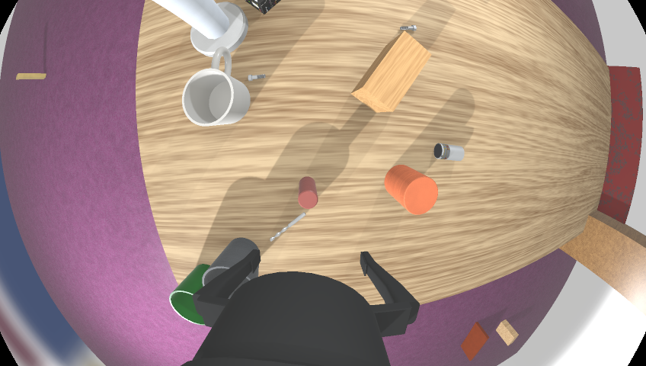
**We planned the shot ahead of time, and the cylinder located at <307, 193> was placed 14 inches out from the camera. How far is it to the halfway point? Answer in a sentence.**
That comes to 7 inches.

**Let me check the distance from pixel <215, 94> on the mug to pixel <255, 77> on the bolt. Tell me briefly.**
Straight line: 3.4 inches.

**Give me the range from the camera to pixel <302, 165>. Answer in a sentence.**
The camera is 17.1 inches from pixel <302, 165>.

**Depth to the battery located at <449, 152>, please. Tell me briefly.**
16.4 inches.

